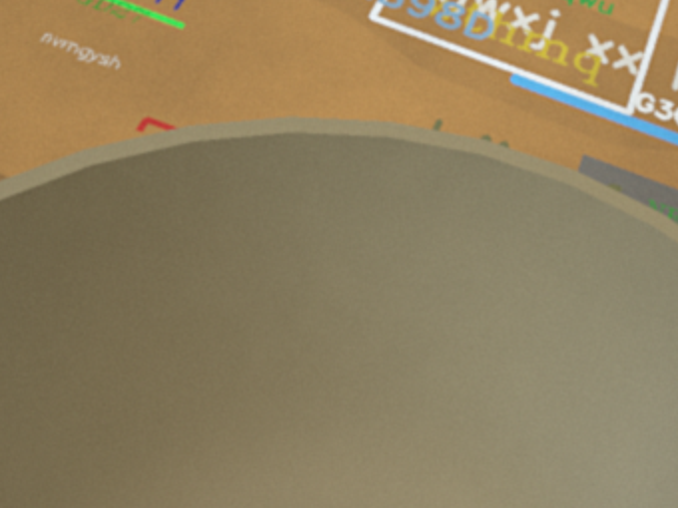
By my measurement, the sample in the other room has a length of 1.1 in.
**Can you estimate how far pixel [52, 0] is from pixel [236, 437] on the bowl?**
4.5 in

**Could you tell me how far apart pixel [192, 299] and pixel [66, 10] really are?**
3.7 in

